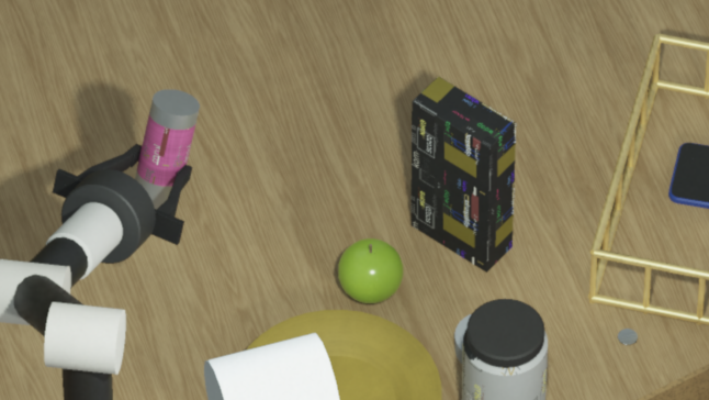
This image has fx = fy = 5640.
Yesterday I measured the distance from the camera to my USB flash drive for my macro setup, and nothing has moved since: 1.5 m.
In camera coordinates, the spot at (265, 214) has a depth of 5.2 m.
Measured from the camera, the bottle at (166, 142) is 5 m away.
